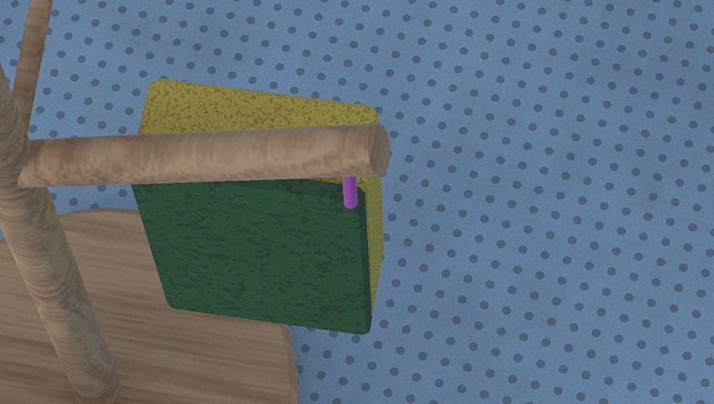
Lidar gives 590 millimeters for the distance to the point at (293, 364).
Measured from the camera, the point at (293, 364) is 590 millimeters away.
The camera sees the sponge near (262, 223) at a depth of 452 millimeters.
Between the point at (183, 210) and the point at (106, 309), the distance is 151 millimeters.
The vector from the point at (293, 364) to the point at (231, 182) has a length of 161 millimeters.
